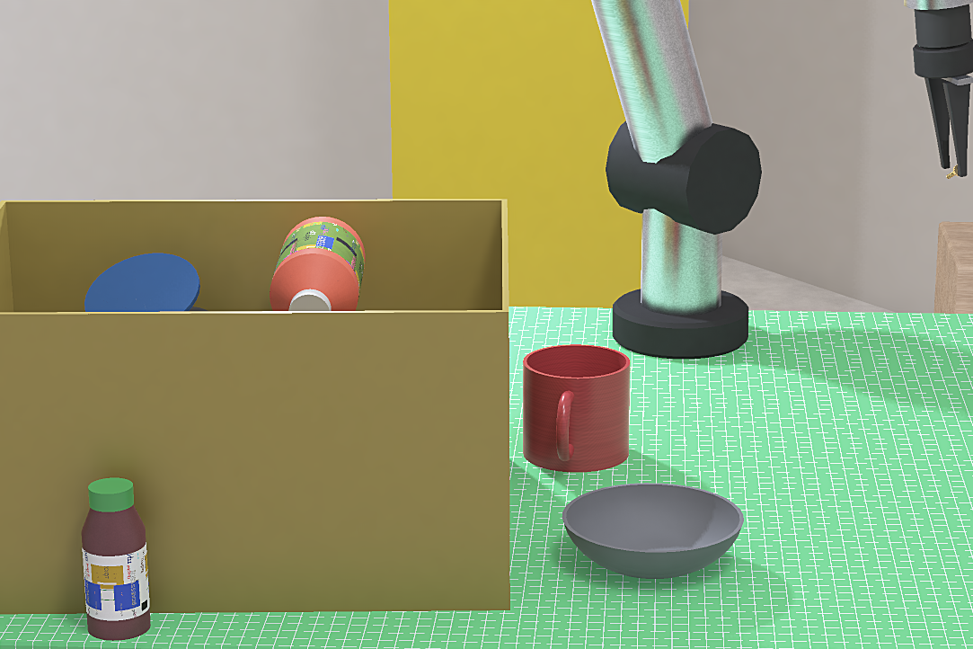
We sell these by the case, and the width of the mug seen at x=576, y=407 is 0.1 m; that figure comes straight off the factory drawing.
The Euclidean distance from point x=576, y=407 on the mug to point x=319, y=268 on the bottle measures 0.32 m.
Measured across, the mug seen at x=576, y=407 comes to 0.1 m.
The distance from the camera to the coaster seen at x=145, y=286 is 2.1 m.
